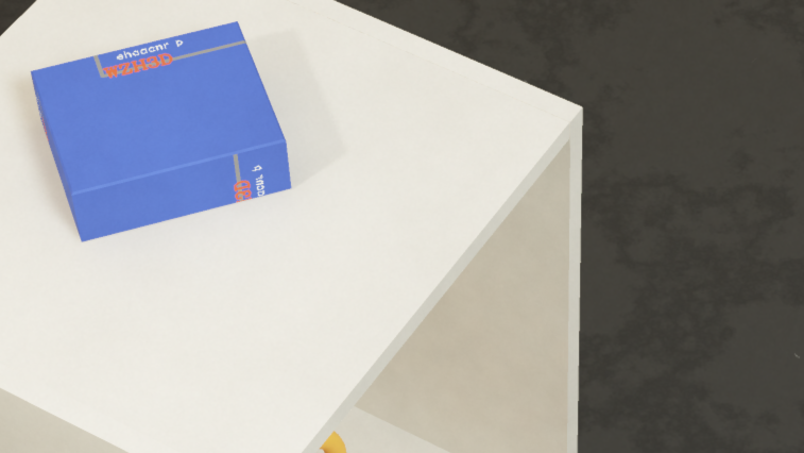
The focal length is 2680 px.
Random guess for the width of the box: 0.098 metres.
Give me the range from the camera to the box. around 1.014 metres
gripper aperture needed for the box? around 0.084 metres
